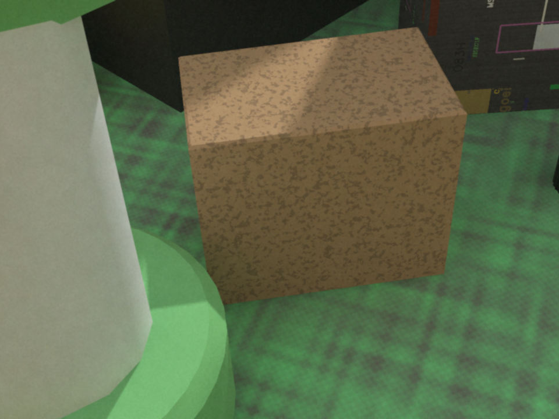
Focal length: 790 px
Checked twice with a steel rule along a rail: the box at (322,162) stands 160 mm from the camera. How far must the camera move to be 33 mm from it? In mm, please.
Going by the figure you gave, it's 127 mm.

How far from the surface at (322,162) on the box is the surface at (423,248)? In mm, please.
37 mm

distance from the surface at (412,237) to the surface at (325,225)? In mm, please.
It comes to 21 mm.

